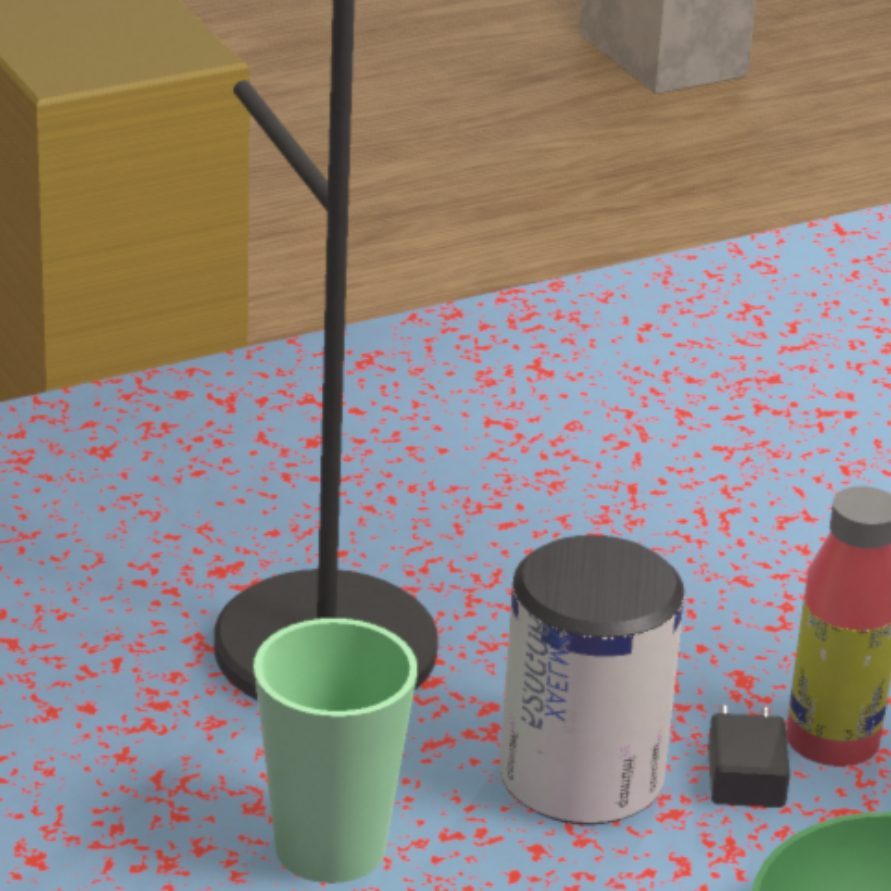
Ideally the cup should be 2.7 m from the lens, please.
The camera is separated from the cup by 1.2 m.
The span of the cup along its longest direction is 0.1 m.
